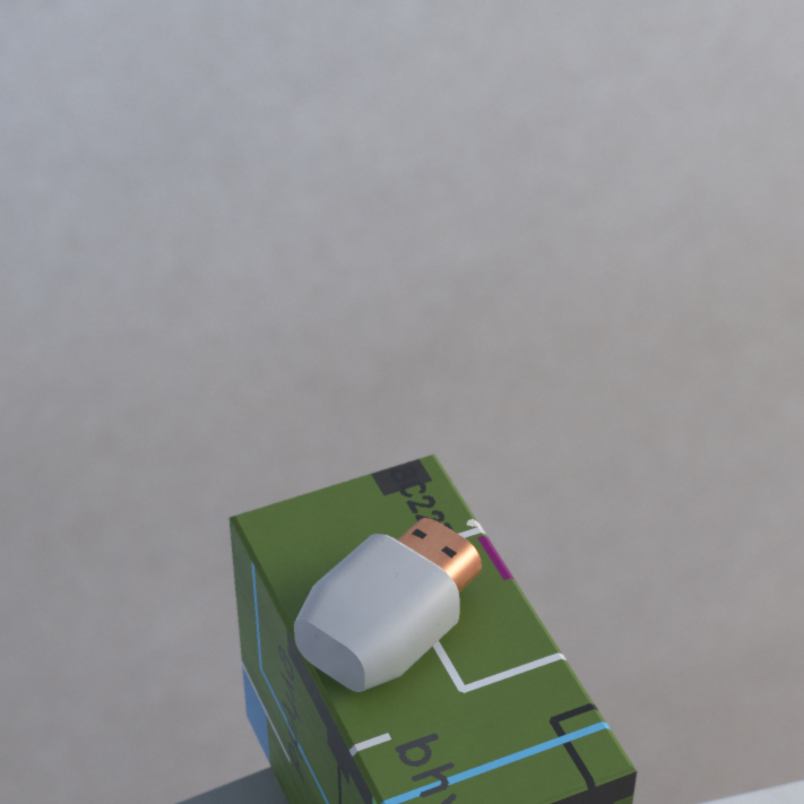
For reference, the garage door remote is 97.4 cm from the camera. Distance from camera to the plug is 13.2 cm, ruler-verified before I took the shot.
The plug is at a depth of 13.2 cm.
